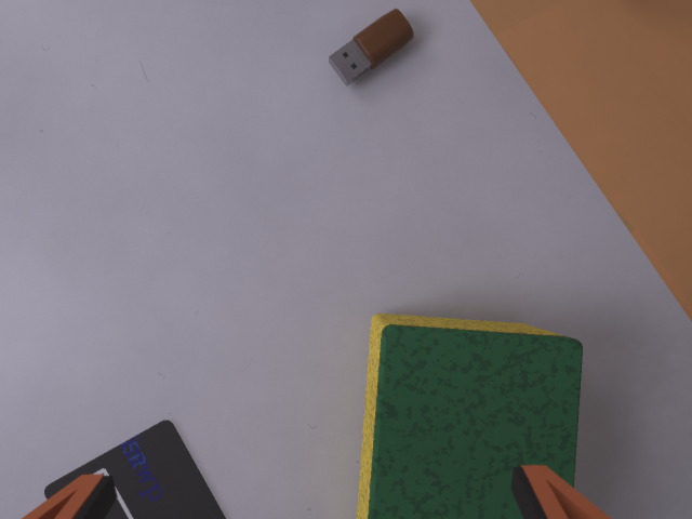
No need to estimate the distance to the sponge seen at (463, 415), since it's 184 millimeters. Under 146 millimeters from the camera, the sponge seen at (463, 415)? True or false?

False.

